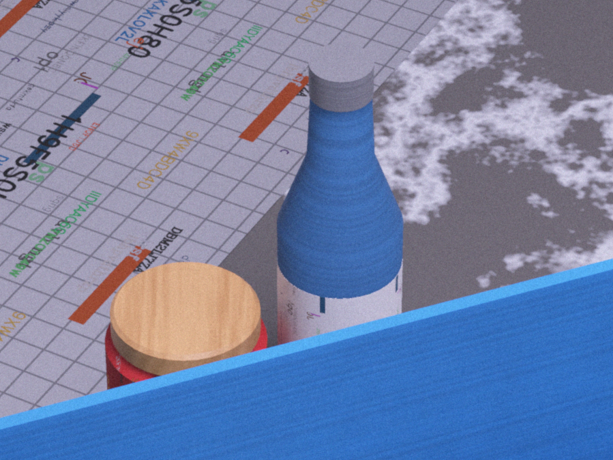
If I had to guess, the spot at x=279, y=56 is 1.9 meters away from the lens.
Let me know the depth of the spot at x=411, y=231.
1.77 meters
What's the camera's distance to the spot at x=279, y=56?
3.29 meters
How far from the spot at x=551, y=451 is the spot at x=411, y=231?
0.33 meters
